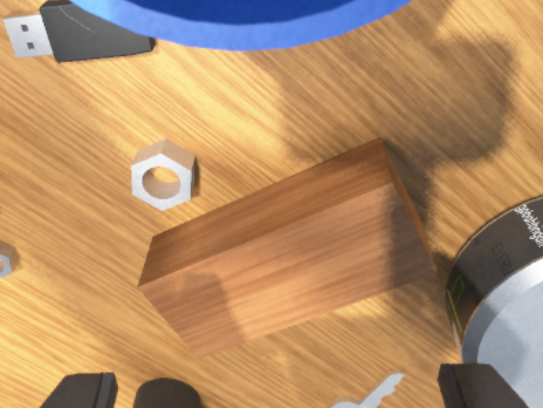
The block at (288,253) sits 19 centimetres from the camera.
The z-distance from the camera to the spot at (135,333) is 25 centimetres.
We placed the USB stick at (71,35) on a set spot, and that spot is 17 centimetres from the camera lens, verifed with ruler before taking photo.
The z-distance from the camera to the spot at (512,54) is 18 centimetres.
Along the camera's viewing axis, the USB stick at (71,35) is 17 centimetres out.
